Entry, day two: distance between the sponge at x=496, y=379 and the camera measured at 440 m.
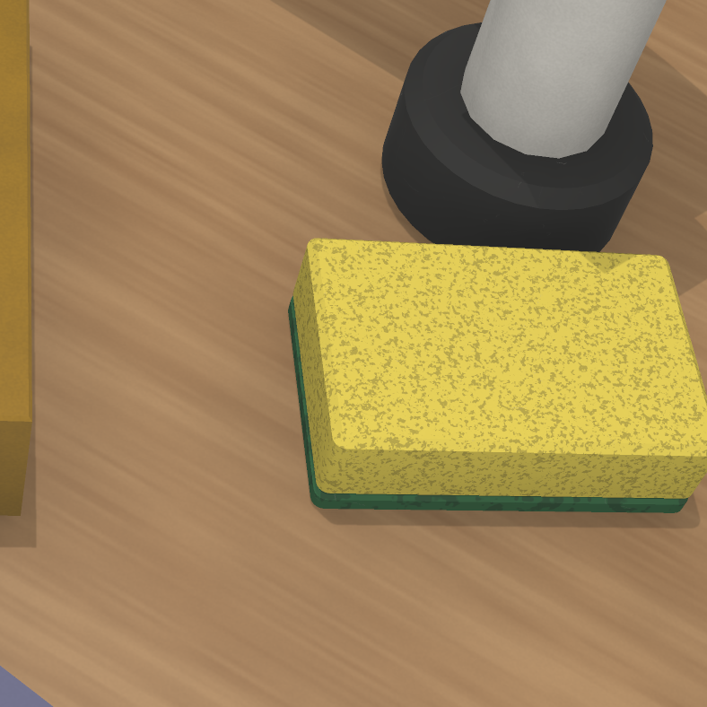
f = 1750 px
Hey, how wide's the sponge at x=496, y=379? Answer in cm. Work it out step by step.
440 m can't be right, so I'll go by the picture.
Depth ≈ 43.6 cm
Edge pixels: (503, 510), (506, 248)
Apparent size = √((506 - 503)² + (510 - 248)²) = 262 px
Real size = depth × apparent size / focal length = 43.6 × 262 / 1750 = 6.5 cm
